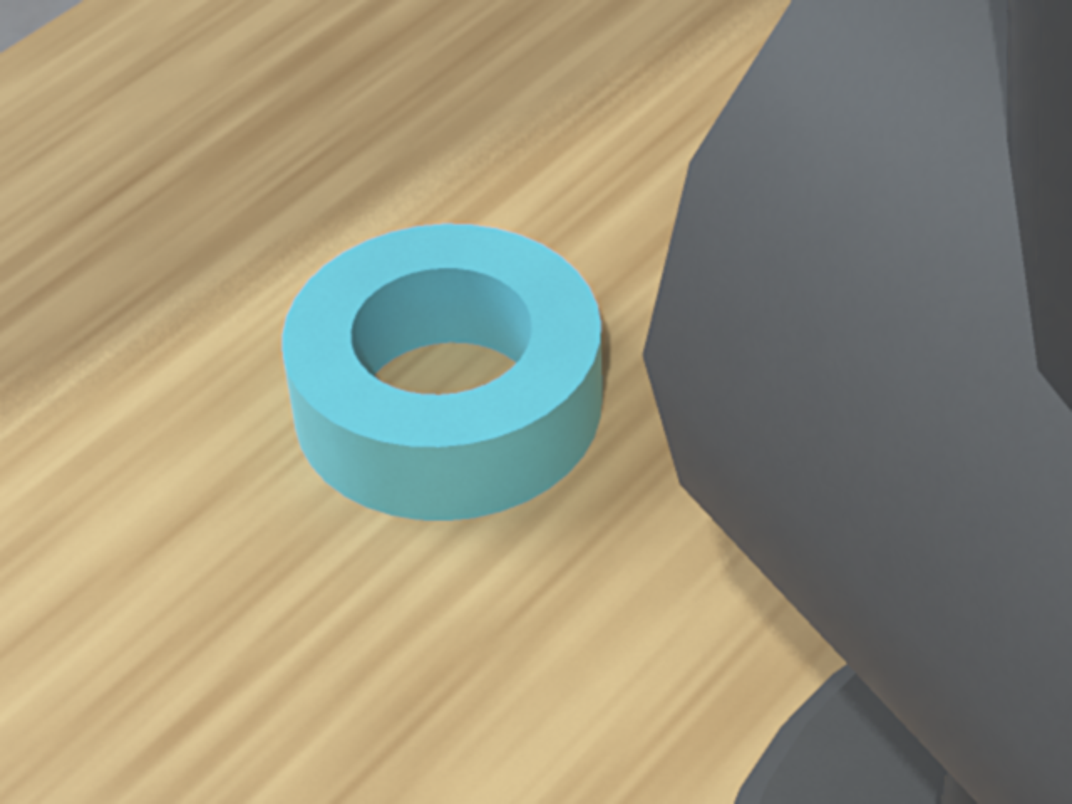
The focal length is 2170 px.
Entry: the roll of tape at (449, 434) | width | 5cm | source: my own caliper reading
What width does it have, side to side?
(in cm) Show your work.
Actual size = 5.0 cm (as stated)
No estimate is needed, so the answer is 5.0 cm.
